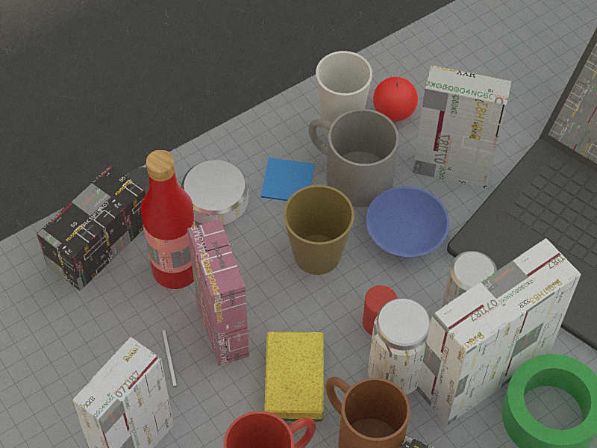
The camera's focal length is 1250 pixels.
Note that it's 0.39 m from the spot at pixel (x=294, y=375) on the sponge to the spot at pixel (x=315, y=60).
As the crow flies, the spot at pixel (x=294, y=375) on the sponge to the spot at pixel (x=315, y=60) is 0.39 m.
